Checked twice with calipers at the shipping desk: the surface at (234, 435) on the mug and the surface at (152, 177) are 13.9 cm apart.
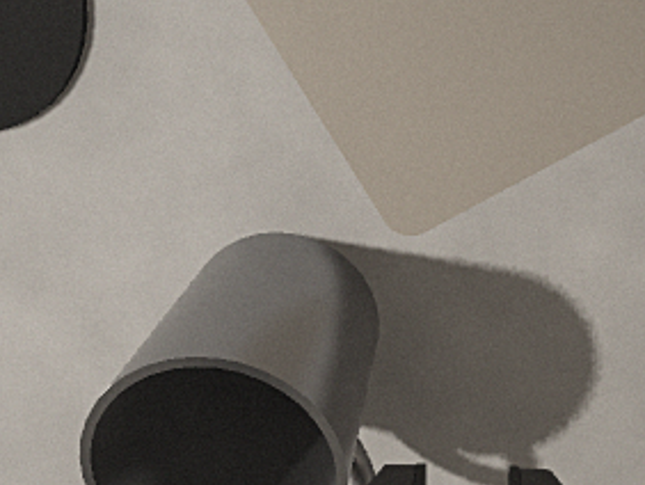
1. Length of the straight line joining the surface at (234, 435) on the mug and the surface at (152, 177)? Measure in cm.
The Euclidean distance from the surface at (234, 435) on the mug to the surface at (152, 177) measures 13.9 cm.
